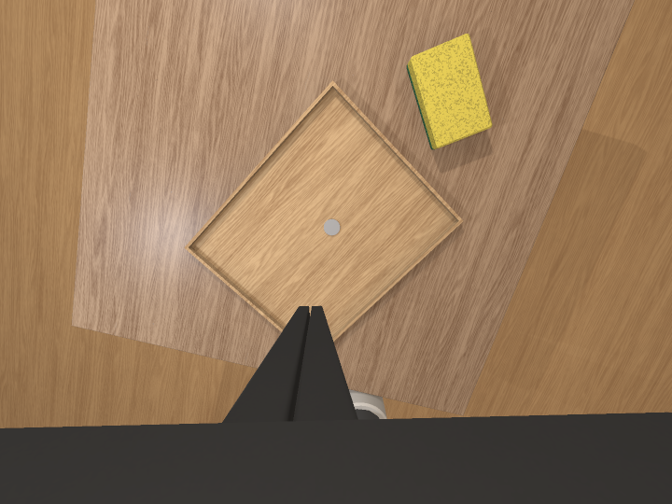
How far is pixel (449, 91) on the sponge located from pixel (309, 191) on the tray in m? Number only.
0.206

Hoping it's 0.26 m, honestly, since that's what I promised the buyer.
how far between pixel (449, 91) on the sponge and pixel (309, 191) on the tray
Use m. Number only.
0.206

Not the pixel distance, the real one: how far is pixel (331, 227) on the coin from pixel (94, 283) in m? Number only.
0.352

